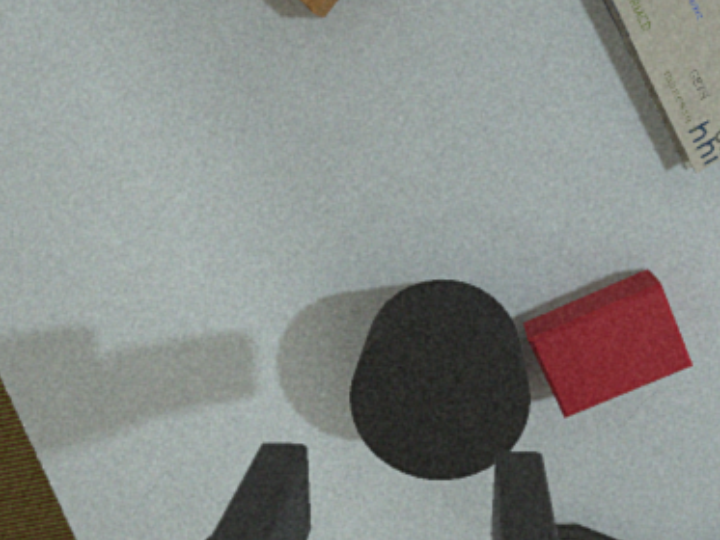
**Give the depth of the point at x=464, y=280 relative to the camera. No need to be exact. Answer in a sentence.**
The z-distance from the camera to the point at x=464, y=280 is 22 cm.

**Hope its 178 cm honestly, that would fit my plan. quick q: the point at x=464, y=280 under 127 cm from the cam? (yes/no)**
Yes.

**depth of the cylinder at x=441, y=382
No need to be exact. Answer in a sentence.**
The camera sees the cylinder at x=441, y=382 at a depth of 19 cm.

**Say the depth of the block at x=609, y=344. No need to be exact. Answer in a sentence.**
The block at x=609, y=344 has a depth from the camera of 20 cm.

